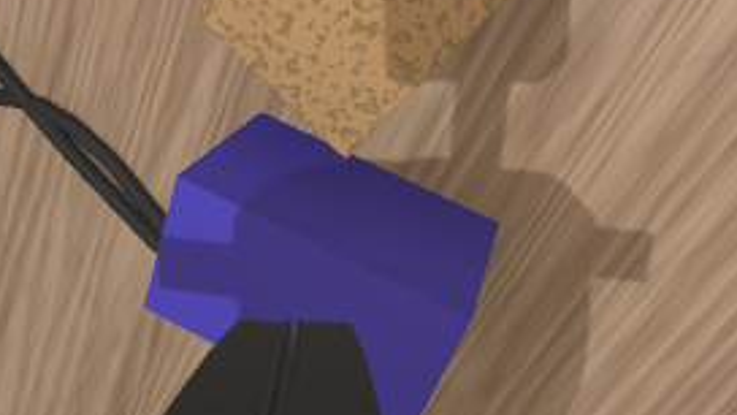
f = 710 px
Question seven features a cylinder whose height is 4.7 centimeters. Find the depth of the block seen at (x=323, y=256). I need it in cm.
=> 18.4 centimeters
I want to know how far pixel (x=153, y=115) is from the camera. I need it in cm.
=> 24.5 centimeters
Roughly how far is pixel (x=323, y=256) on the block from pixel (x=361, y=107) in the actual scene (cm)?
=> 4.3 centimeters
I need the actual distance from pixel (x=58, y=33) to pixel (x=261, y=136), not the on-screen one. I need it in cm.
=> 8.7 centimeters
